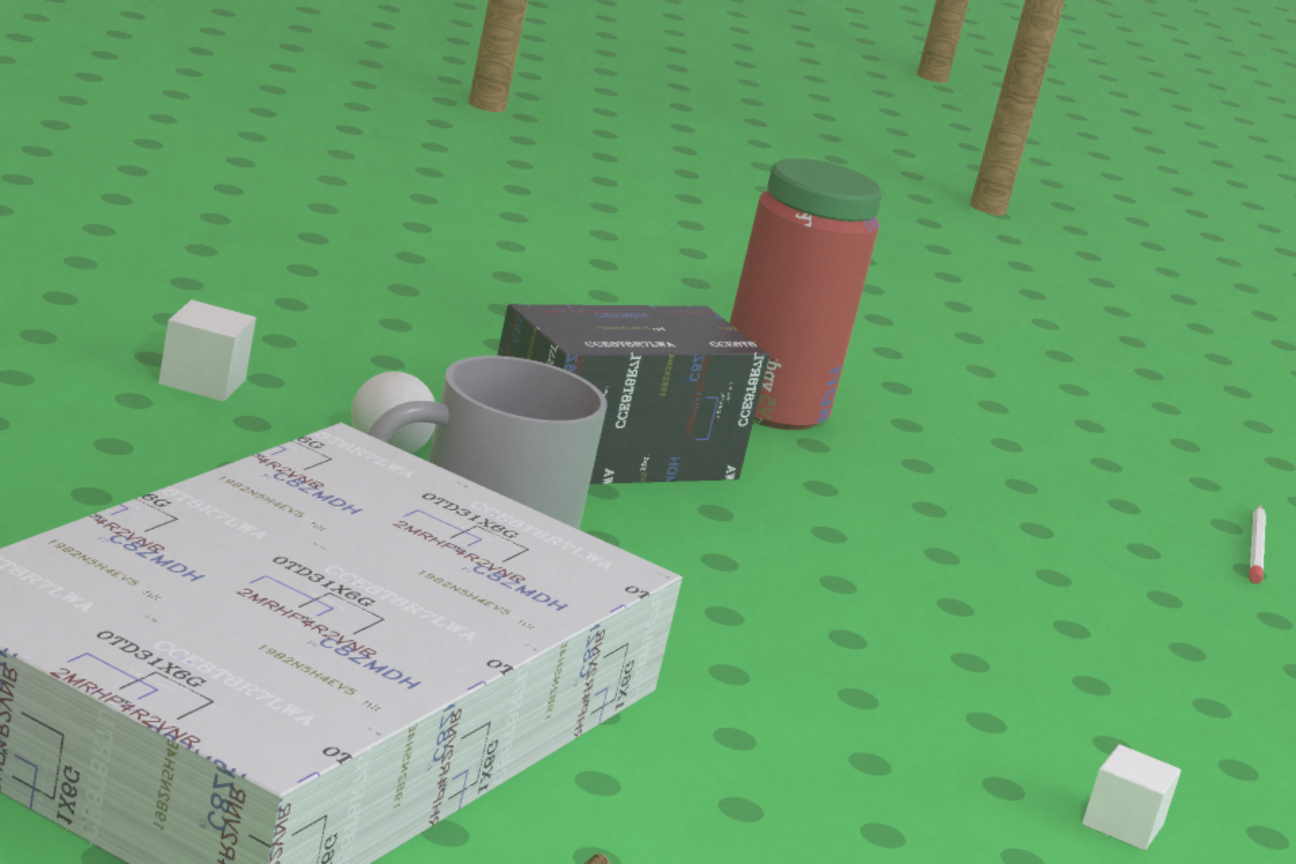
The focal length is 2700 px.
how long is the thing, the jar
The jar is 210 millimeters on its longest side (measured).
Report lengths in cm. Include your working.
Actual span ≈ 21.0 cm (as stated)
There's nothing to calculate: the length is 21.0 cm.
